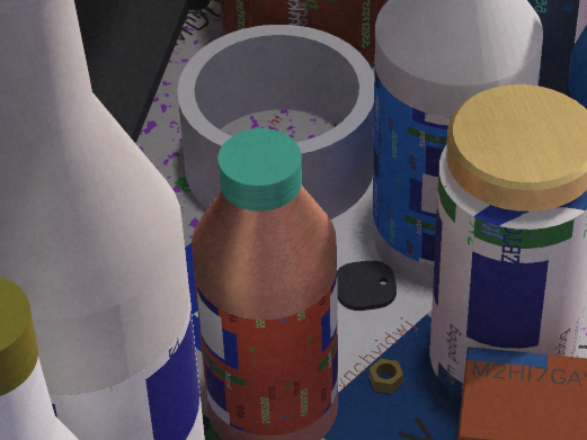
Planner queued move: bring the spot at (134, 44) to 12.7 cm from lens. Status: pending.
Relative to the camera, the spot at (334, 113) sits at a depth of 84.4 cm.
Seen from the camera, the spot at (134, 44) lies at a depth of 88 cm.
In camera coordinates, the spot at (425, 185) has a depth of 72.7 cm.
